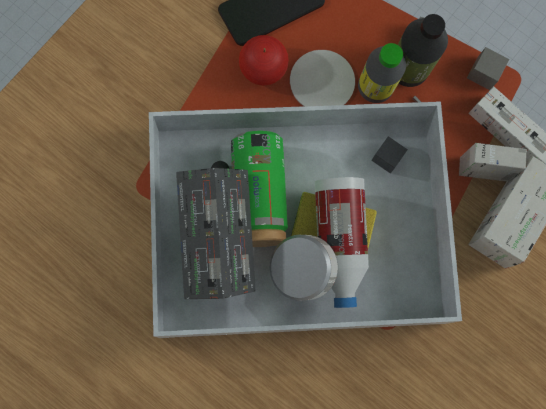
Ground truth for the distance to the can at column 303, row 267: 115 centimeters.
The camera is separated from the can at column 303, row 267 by 115 centimeters.
